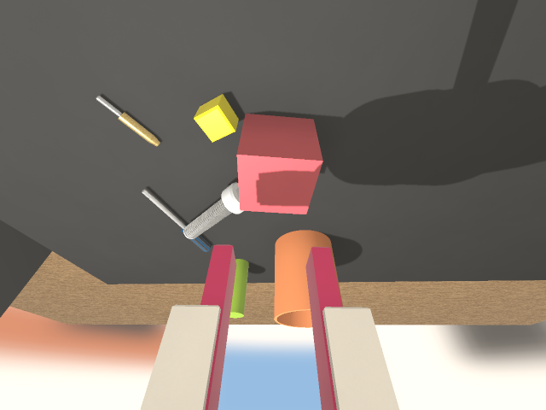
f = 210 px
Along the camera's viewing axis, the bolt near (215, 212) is 24cm out.
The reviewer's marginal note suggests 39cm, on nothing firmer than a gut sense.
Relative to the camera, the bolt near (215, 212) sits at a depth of 24cm.
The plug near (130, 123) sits 18cm from the camera.
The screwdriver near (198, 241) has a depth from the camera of 30cm.
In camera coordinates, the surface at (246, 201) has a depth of 17cm.
